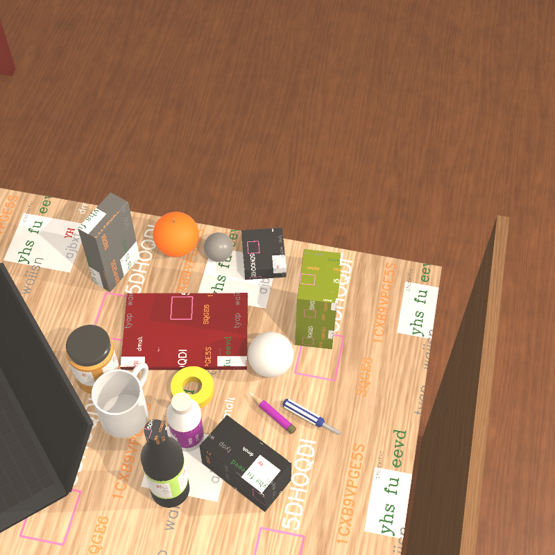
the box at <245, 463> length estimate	0.5ft.
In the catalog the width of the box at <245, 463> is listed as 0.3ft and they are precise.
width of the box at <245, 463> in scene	0.3ft.
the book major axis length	0.7ft.
